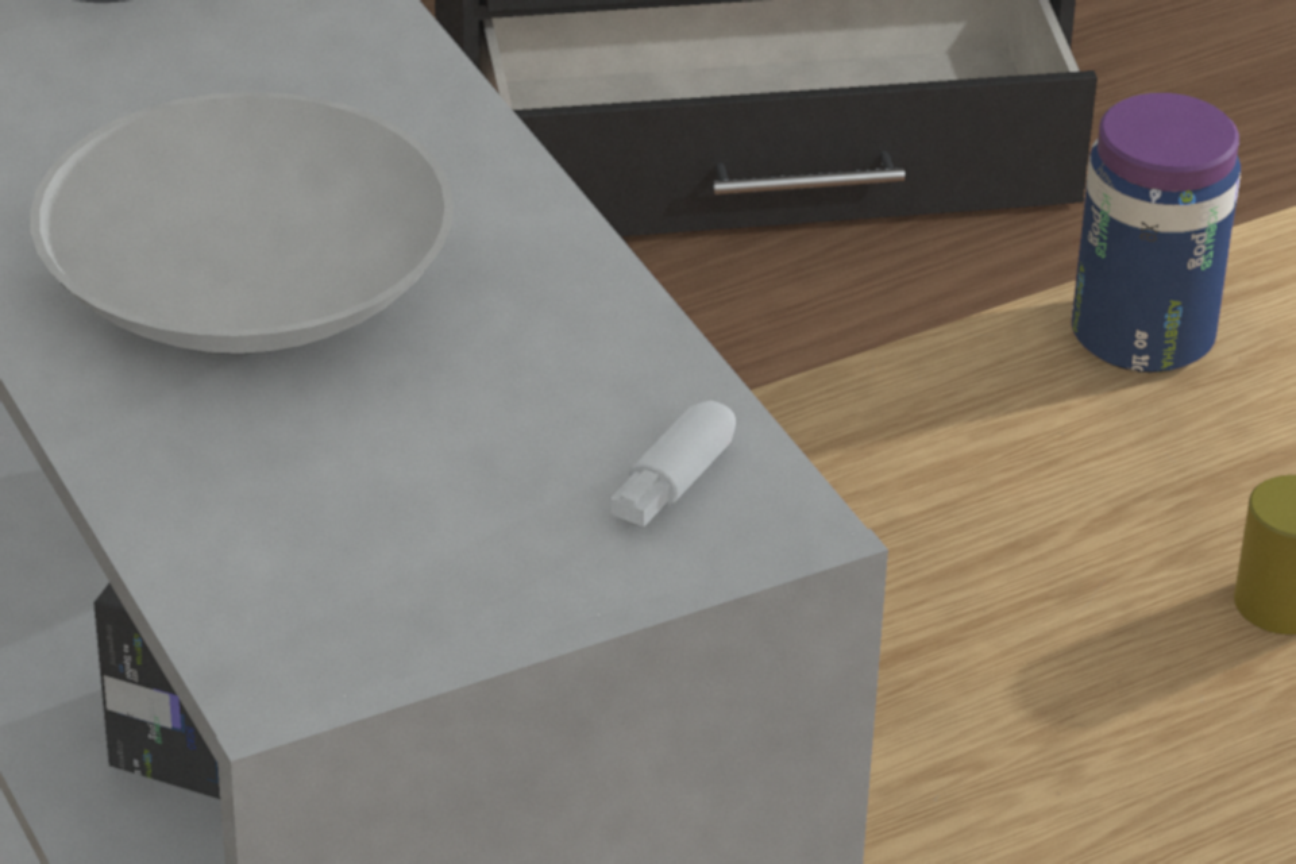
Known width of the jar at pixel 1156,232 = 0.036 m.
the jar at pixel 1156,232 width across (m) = 0.036
